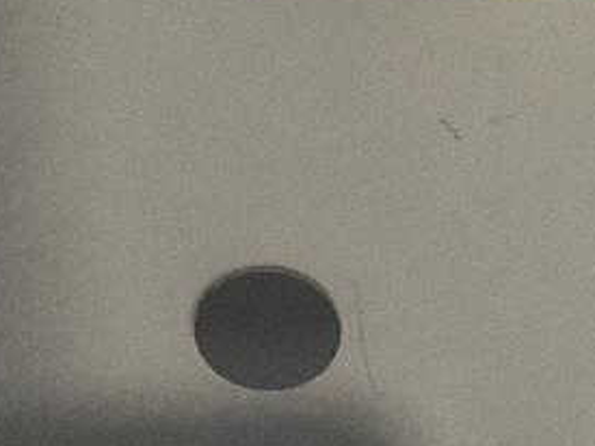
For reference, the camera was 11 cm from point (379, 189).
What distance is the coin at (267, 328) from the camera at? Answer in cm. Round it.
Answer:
12 cm.
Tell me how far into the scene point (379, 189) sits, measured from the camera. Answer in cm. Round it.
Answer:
11 cm.
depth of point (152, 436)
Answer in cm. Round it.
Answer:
13 cm.
